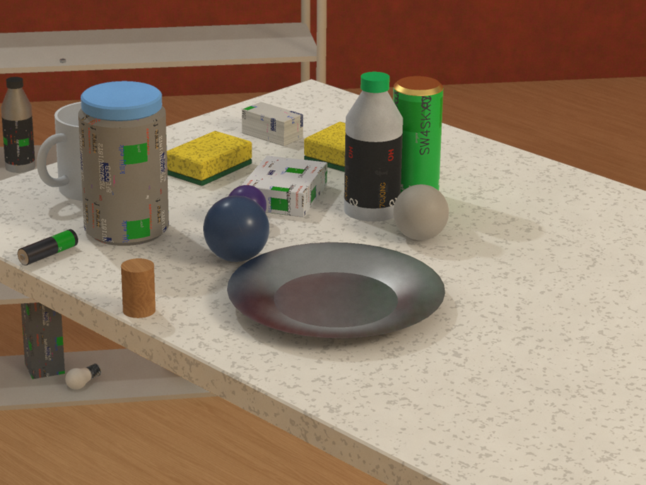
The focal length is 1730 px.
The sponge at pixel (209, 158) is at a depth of 1.9 metres.
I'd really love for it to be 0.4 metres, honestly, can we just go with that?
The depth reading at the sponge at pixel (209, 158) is 1.9 metres.
